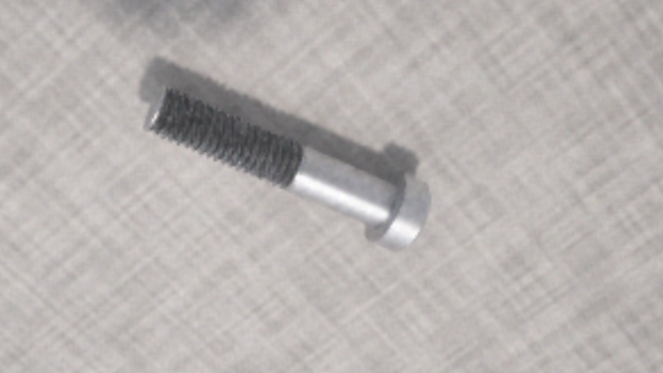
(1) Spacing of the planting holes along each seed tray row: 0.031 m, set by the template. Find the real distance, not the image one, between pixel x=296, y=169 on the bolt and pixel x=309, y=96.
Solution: 0.013 m
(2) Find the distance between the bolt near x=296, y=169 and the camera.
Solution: 0.154 m
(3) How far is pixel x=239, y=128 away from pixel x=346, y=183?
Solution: 0.019 m
